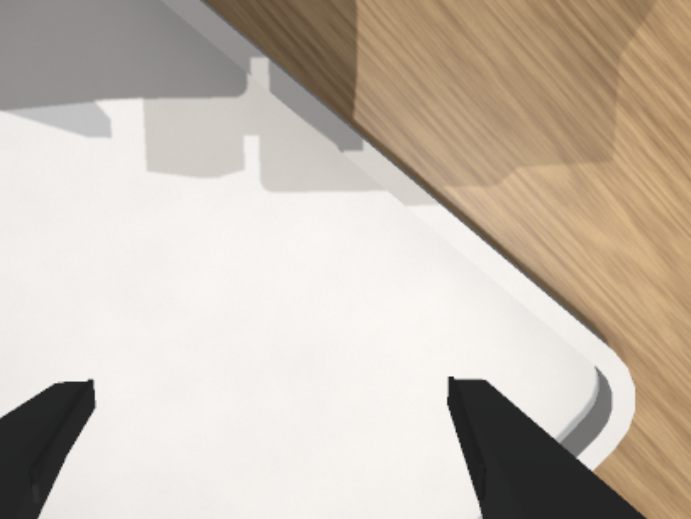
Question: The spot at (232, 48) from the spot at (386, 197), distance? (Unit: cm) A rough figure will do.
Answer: 7

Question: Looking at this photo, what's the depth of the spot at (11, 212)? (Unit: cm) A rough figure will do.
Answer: 25

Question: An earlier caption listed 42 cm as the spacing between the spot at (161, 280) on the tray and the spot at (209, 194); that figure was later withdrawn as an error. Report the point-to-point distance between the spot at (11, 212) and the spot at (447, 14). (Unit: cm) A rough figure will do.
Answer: 15

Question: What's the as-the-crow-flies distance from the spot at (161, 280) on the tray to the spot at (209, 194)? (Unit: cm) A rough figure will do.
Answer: 3

